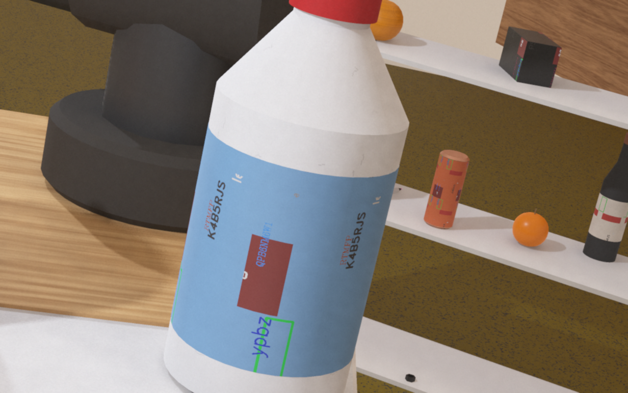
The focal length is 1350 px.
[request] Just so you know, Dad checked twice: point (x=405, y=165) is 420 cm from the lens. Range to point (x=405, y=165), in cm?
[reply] 420 cm.
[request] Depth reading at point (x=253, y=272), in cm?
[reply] 48 cm.
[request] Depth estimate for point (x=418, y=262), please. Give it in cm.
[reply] 338 cm.
